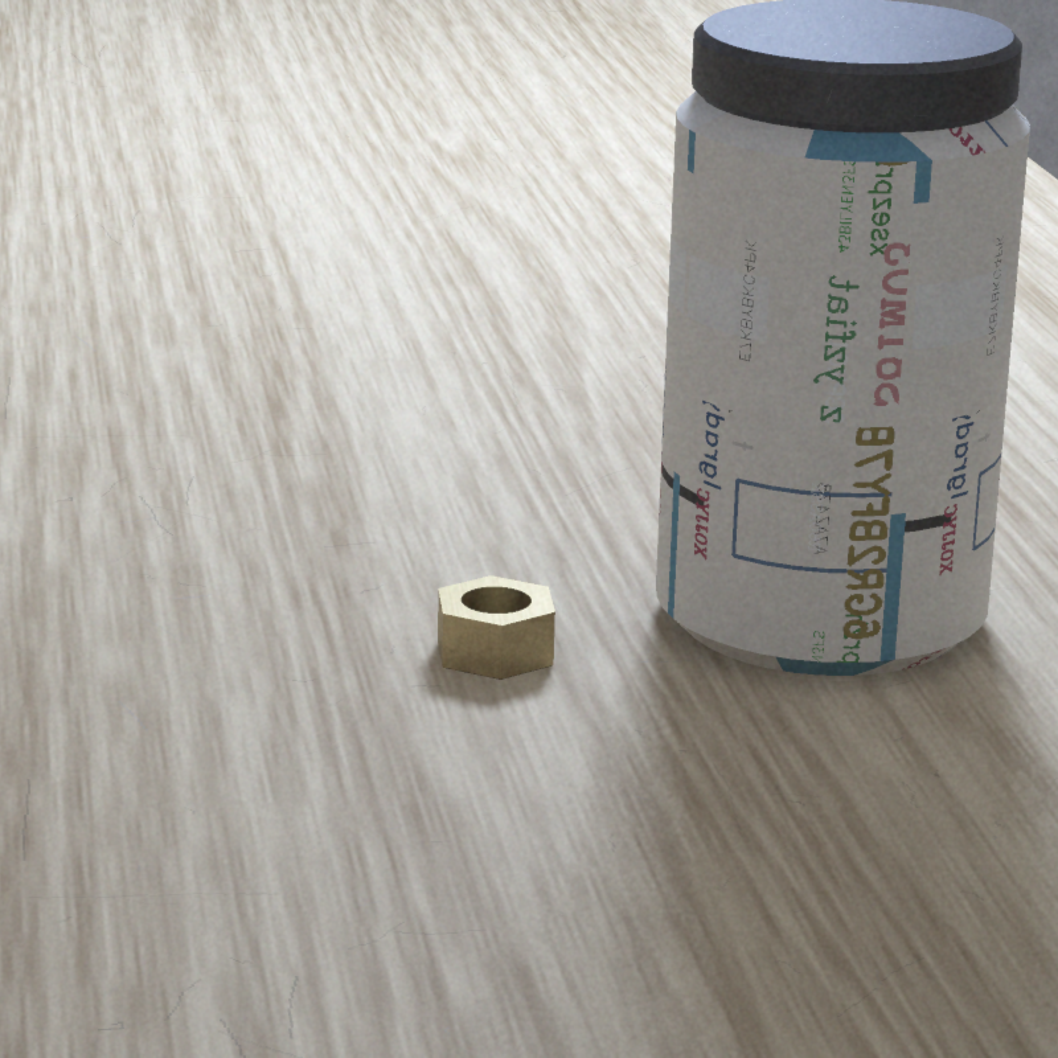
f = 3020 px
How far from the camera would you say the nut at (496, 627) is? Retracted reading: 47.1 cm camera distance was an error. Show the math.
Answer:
Real size ≈ 2.6 cm
Edges: (438, 627), (553, 627)
Apparent size = 553 − 438 = 115 px
Depth = focal length × real size / apparent size = 3020 × 2.6 / 115 = 68.3 cm
